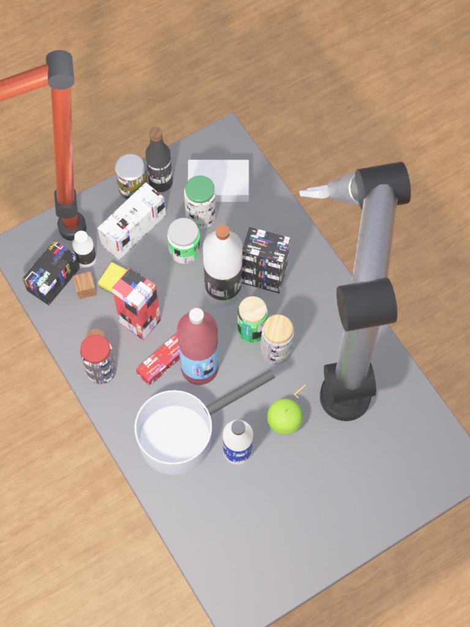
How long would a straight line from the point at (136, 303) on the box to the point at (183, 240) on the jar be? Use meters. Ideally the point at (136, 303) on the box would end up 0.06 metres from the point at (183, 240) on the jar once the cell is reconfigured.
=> 0.25 metres
